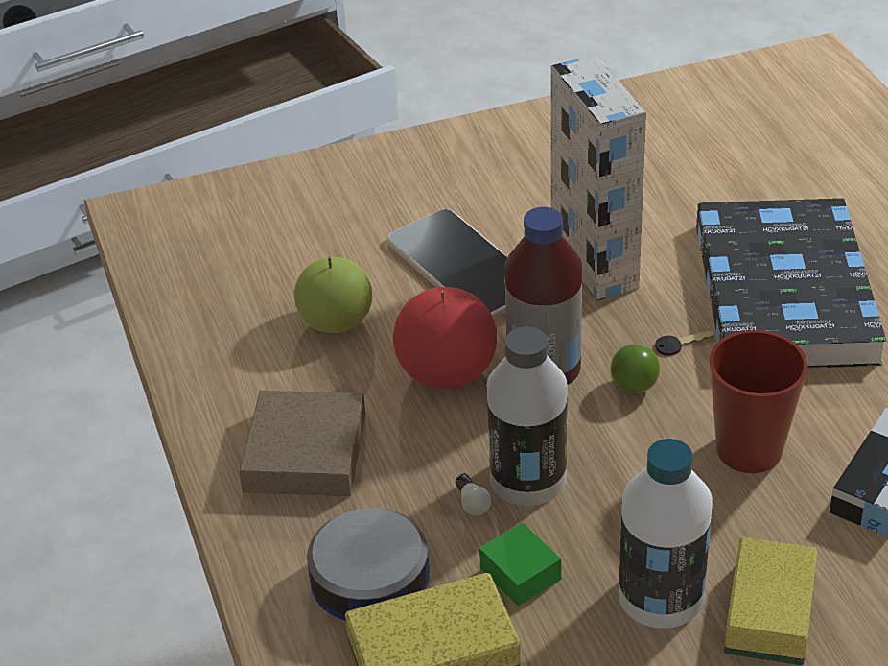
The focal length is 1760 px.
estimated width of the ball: 0.04 meters
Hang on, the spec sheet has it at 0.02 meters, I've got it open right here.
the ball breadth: 0.02 meters
